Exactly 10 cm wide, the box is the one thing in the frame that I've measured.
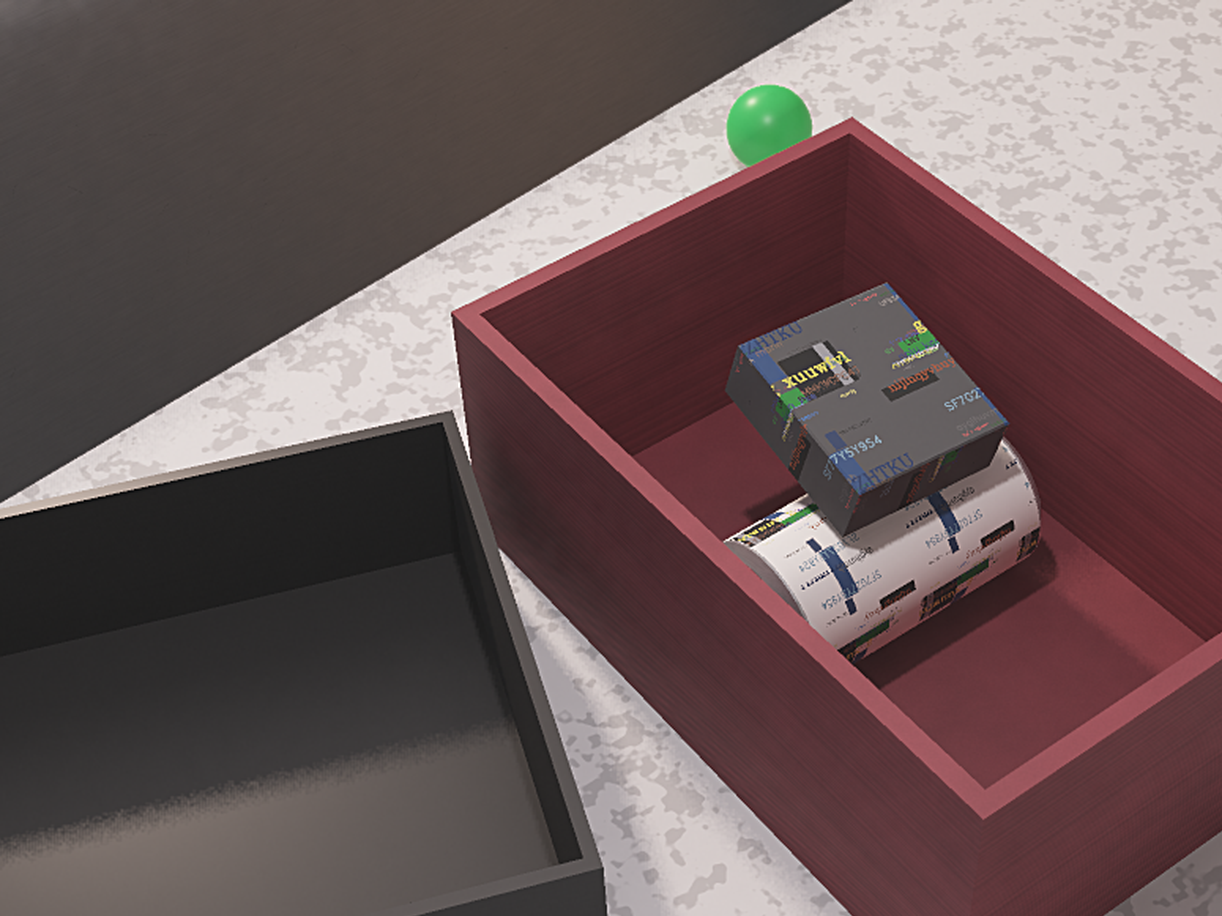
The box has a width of 10 cm.
